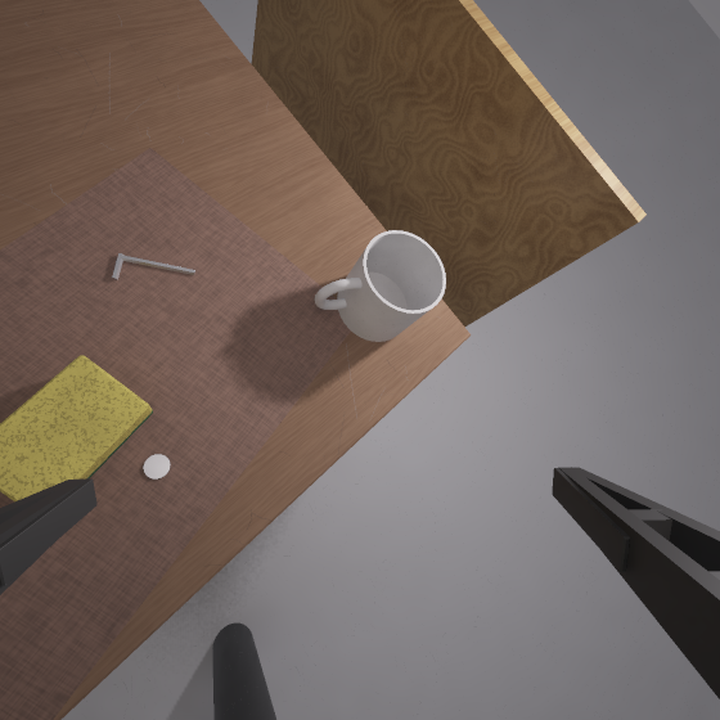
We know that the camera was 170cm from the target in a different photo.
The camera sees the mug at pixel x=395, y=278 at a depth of 45cm.
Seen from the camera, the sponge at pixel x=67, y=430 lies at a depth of 29cm.
